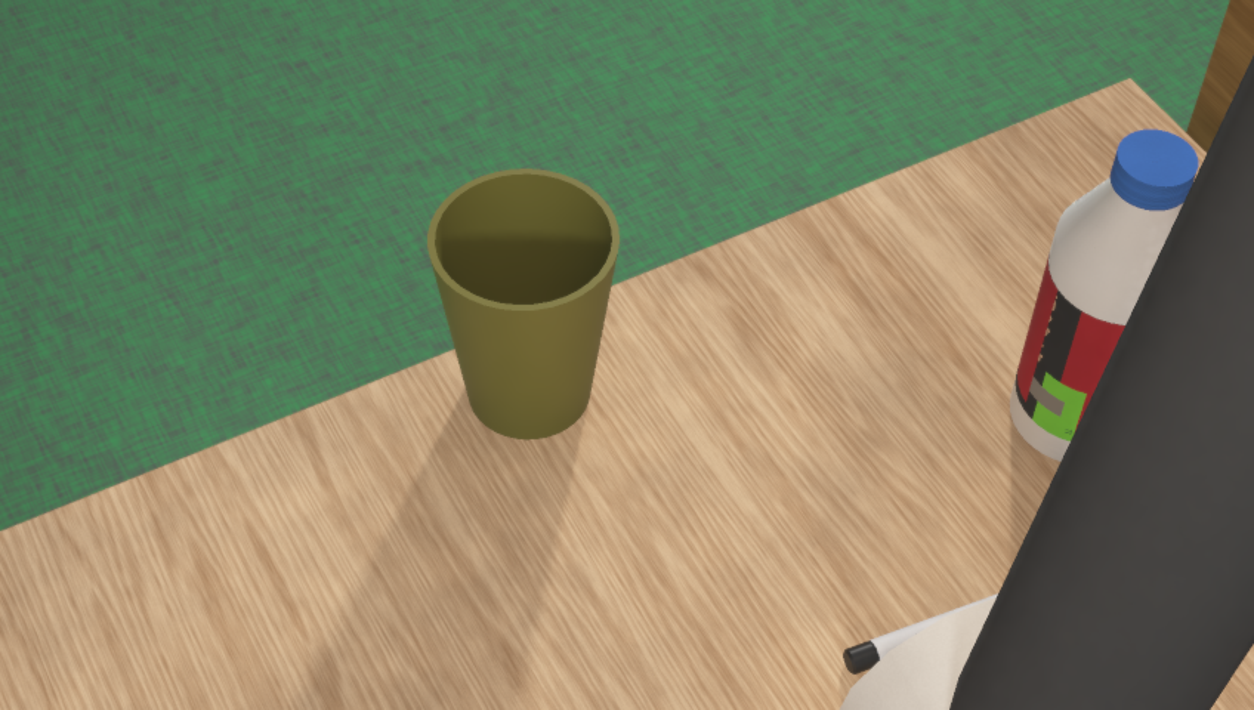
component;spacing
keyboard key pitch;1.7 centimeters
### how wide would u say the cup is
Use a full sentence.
The span of the cup from edge to edge is 6.9 centimeters.

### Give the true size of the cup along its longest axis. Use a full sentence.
The overall length of the cup works out to 11.3 centimeters.

